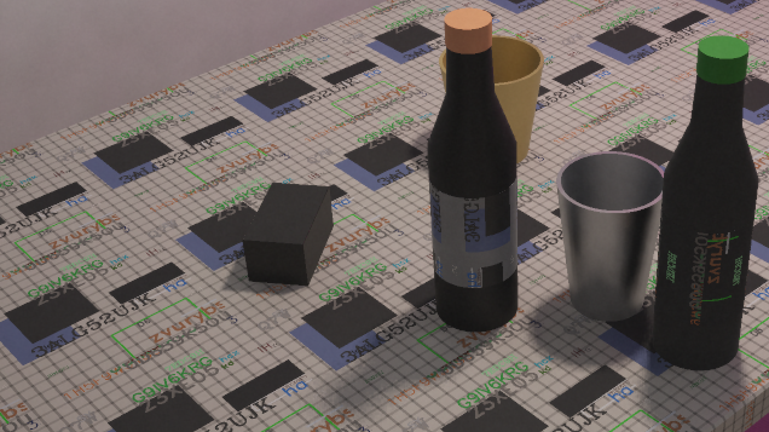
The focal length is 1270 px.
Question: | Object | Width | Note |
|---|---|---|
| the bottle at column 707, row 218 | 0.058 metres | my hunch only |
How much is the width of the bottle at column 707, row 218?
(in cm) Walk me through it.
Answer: Distance ≈ 80.7 cm
Opposite edges: (662, 197), (755, 208)
Span in pixels = sqrt((755 - 662)^2 + (208 - 197)^2) = 94 px
Real span = distance * span in pixels / focal length = 80.7 * 94 / 1270 = 6.0 cm
